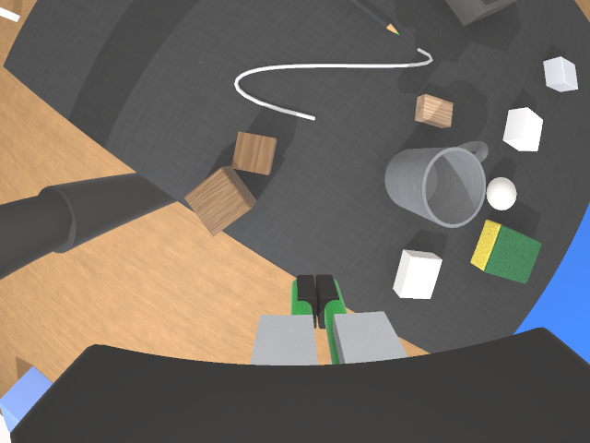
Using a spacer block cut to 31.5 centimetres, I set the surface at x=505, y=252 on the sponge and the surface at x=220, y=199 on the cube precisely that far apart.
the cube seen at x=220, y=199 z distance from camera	23.2 centimetres
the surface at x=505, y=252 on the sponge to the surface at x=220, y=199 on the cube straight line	31.5 centimetres
